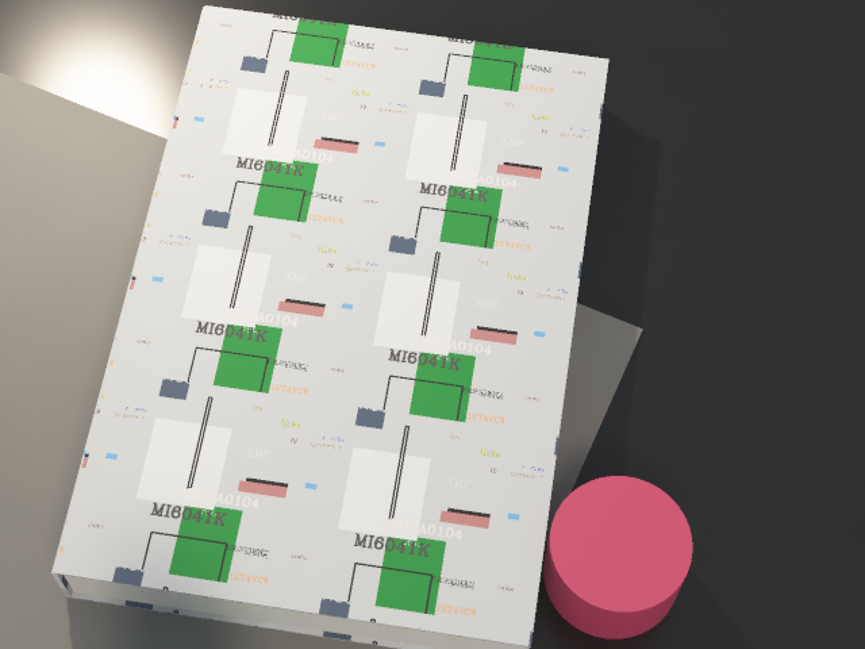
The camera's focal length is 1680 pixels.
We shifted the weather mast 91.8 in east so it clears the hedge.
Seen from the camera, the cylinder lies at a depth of 23 in.
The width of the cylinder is 1.9 in.
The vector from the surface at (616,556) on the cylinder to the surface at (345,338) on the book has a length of 5.1 in.
